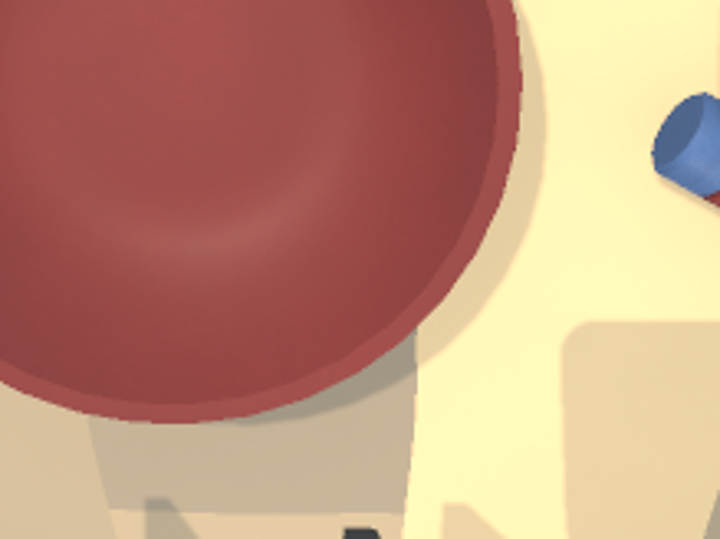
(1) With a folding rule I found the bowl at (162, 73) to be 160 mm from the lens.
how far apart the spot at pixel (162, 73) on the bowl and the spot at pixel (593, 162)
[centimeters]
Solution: 6.6 cm
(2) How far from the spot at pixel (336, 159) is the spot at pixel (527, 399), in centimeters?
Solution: 5.2 cm
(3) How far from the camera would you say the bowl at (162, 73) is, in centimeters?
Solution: 16 cm
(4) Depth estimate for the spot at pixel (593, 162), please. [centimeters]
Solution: 17.4 cm
